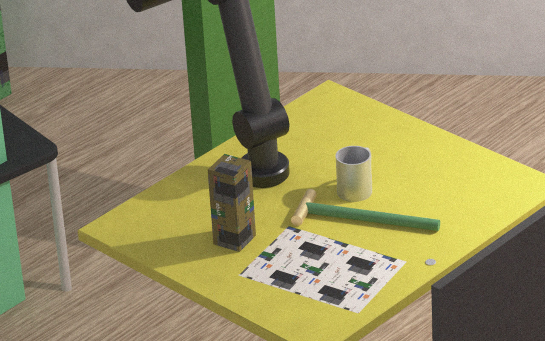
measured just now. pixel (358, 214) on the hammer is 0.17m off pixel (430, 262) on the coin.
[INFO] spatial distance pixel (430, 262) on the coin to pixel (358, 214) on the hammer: 0.17m
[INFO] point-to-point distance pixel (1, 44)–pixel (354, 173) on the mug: 1.79m
